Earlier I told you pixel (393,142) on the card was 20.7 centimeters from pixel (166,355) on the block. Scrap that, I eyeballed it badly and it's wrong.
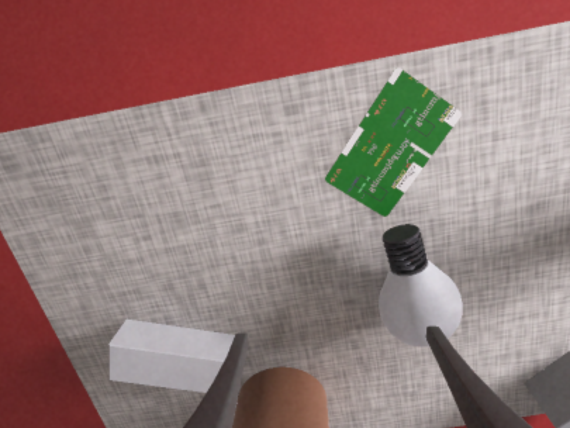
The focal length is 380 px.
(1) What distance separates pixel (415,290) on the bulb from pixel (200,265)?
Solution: 15.8 centimeters
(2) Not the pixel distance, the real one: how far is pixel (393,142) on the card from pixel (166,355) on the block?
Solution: 22.2 centimeters
